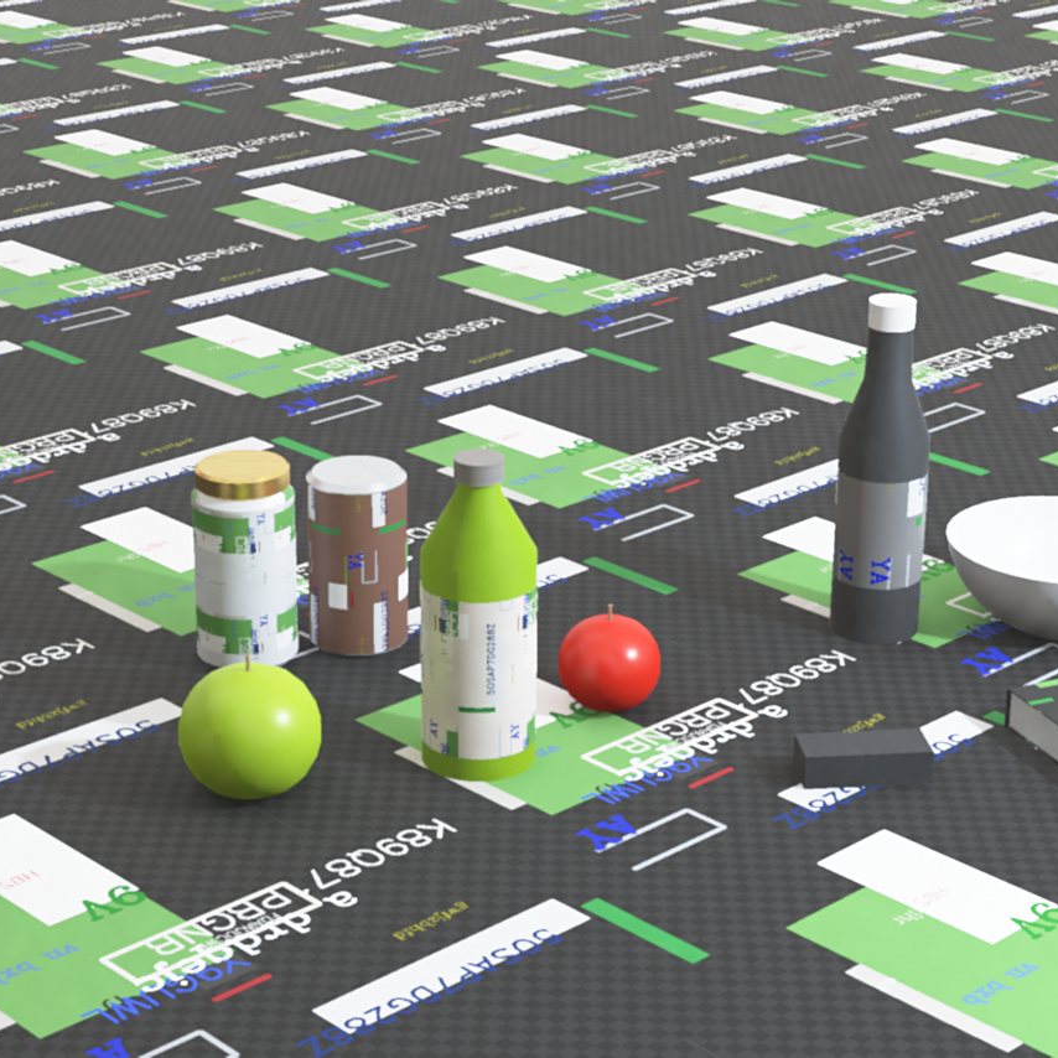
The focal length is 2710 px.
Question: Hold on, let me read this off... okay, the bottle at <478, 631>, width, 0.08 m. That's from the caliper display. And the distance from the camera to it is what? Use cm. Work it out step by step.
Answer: Physical size = 8.0 cm, as given
Endpoints: (420, 615), (535, 615)
Apparent size = 535 − 420 = 115 px
Distance from the camera = focal length × physical size ÷ apparent size = 2710 × 8.0 ÷ 115 = 188.5 cm
